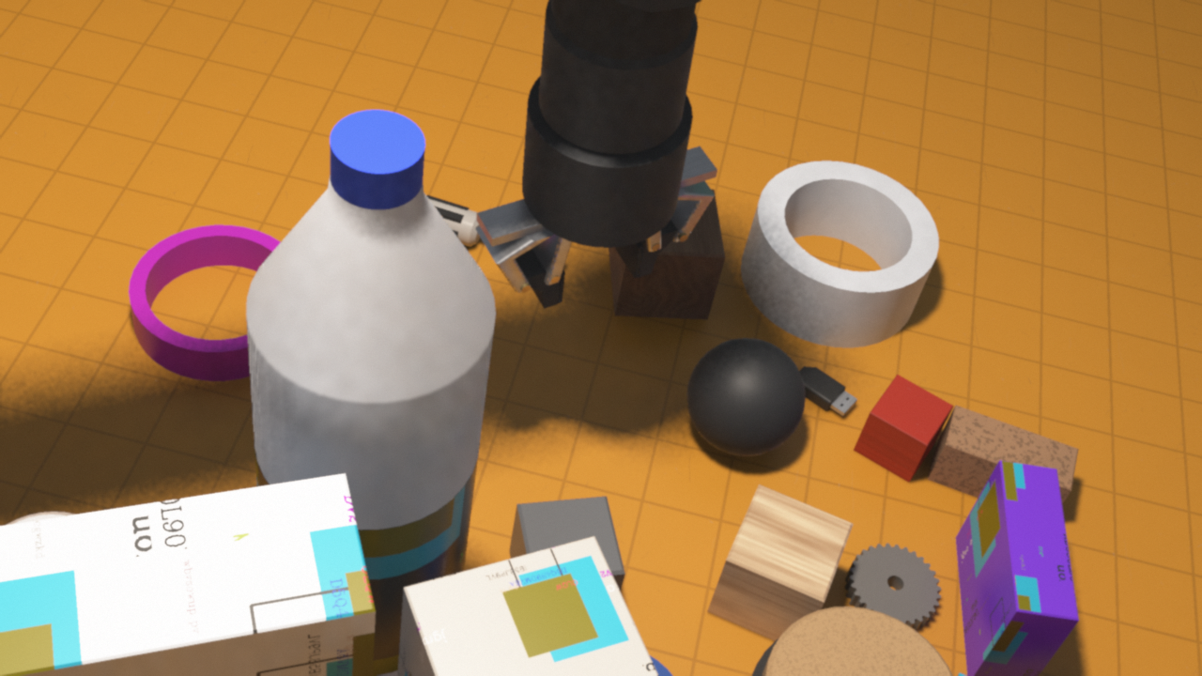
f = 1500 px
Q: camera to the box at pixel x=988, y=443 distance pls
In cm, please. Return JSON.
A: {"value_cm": 79.3}
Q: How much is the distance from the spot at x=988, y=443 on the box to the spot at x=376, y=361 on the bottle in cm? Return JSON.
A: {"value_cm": 40.9}
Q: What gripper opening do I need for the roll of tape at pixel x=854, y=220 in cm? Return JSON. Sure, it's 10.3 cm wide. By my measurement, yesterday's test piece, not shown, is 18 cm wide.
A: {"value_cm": 10.3}
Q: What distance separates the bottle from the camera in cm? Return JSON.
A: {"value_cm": 49.9}
